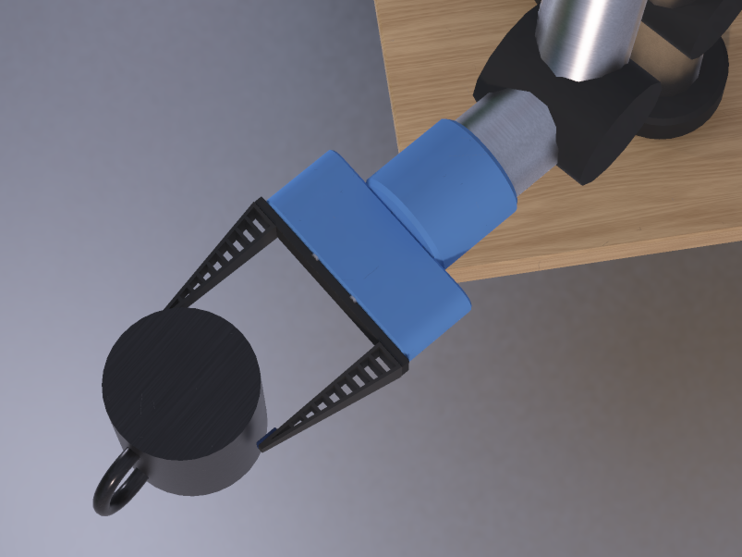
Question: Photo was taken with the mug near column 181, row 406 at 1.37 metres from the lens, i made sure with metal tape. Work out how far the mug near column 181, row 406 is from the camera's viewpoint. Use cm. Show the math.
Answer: Distance ~ 137.0 cm (your figure)
No estimate is needed, so the answer is 137.0 cm.
